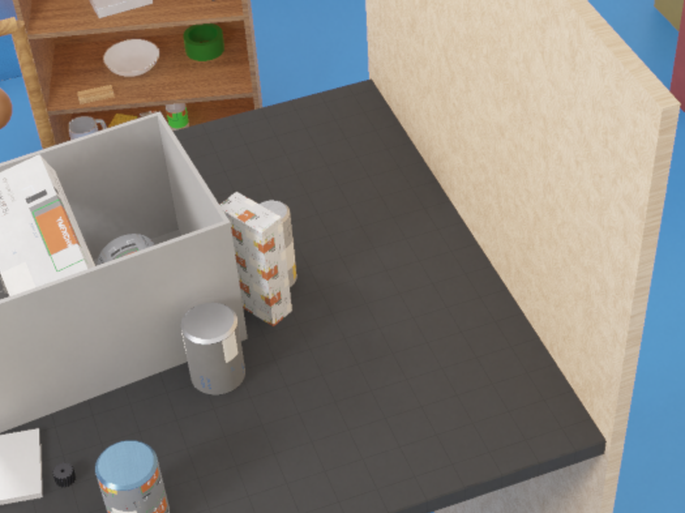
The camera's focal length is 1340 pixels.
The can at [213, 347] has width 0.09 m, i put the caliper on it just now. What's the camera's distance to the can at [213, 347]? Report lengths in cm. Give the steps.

Actual size: about 9.0 cm (your figure)
Edge pixels: (186, 353), (240, 344)
Size in pixels = sqrt((240 - 186)^2 + (353 - 344)^2) = 55 px
Distance from the camera = focal length * actual size / size in pixels = 1340 * 9.0 / 55 = 219.3 cm
